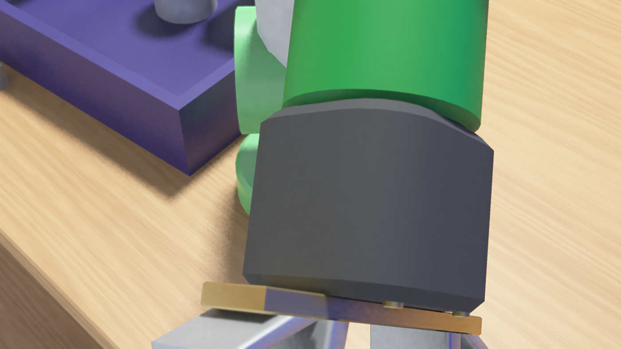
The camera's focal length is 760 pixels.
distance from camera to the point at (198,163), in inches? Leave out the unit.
26
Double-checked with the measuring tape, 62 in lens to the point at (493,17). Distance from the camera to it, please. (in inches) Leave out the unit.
62
